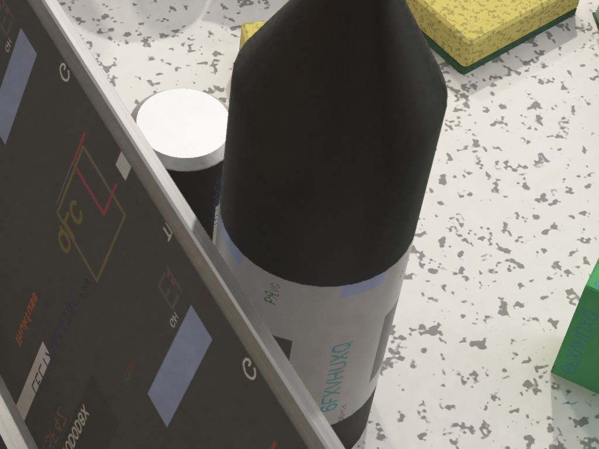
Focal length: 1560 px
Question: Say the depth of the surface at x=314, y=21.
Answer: Around 23.2 inches

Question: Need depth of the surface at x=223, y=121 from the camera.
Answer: Around 29.4 inches

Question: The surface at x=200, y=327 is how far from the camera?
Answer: Around 24.8 inches

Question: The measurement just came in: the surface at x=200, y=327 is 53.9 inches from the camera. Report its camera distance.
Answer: 53.9 inches

